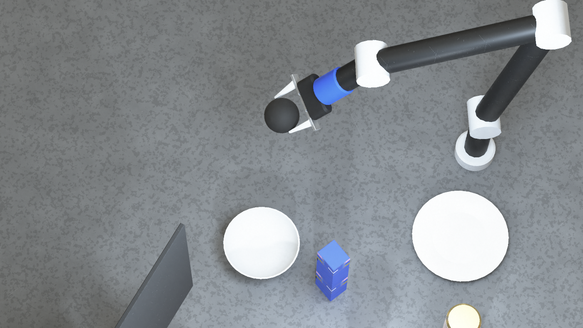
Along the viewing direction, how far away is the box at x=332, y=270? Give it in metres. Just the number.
3.19
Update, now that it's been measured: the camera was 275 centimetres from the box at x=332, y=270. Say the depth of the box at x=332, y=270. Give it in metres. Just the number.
2.75
